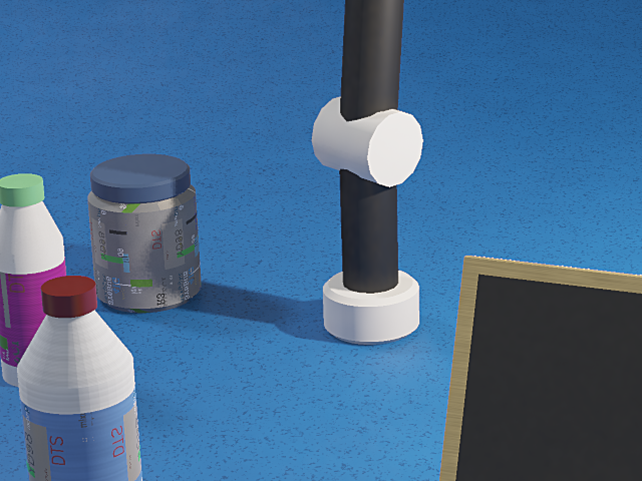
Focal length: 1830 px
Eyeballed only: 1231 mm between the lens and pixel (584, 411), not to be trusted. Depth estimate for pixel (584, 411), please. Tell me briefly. The z-distance from the camera to pixel (584, 411) is 931 mm.
